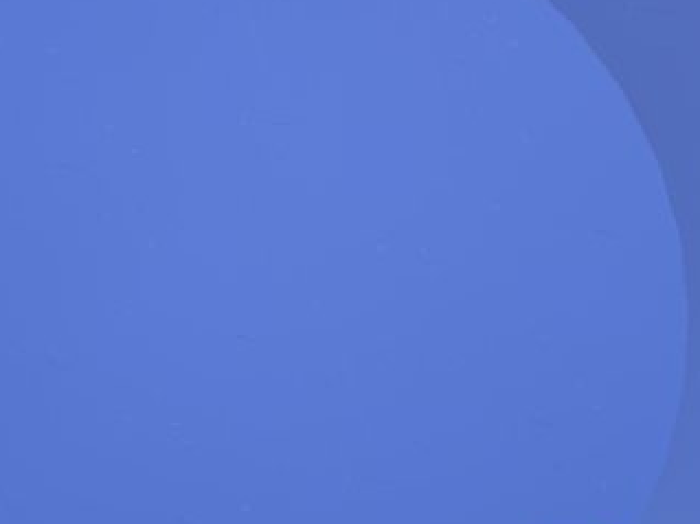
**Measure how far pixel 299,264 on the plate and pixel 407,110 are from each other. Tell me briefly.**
27 millimetres

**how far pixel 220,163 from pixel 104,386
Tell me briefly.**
About 37 millimetres apart.

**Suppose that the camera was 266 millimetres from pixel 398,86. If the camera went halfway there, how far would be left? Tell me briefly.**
That comes to 133 millimetres.

